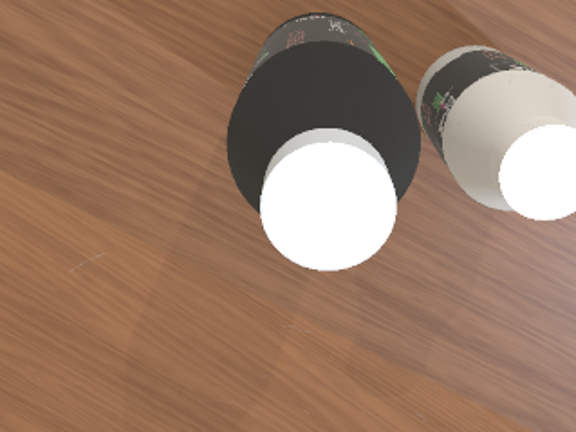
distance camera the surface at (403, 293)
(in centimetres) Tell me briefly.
The camera is separated from the surface at (403, 293) by 35.6 centimetres.

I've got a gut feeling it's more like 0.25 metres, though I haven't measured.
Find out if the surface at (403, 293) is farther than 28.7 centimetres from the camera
yep

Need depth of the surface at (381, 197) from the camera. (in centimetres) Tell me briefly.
The distance between the lens and the surface at (381, 197) is 15.8 centimetres.

